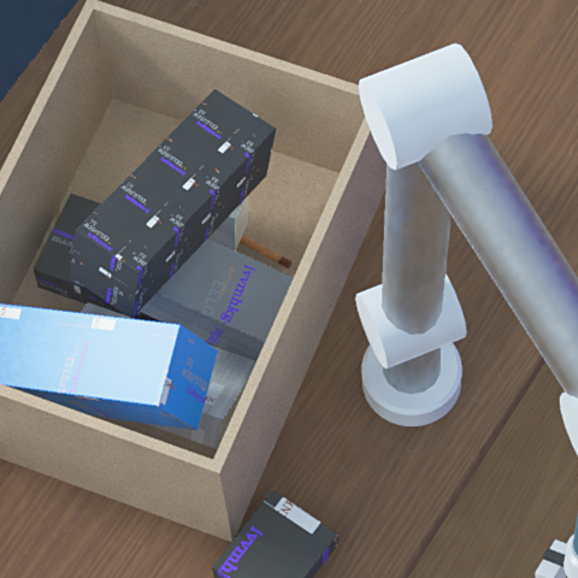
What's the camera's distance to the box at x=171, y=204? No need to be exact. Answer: approx. 2.3 m
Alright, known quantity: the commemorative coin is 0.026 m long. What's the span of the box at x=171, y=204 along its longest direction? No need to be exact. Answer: approx. 0.2 m
